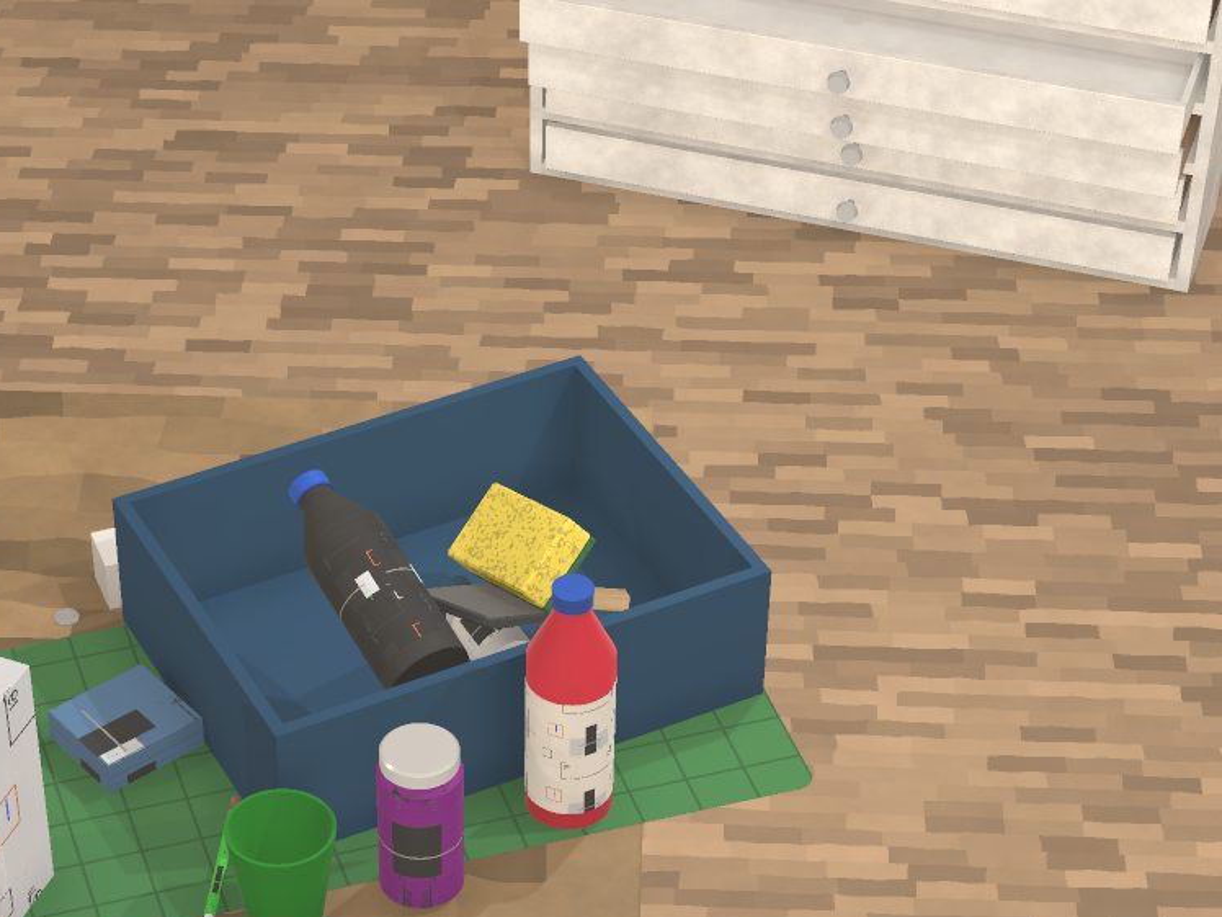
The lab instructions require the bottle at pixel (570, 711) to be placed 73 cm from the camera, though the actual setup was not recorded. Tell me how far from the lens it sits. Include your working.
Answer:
Real size ≈ 6.3 cm
Opposite edges: (527, 700), (615, 702)
Apparent size = √((615 - 527)² + (702 - 700)²) = 88 px
Focal length ≈ 3550 px
Distance from the camera = focal length · real size / apparent size = 3550 · 6.3 / 88 = 254.1 cm
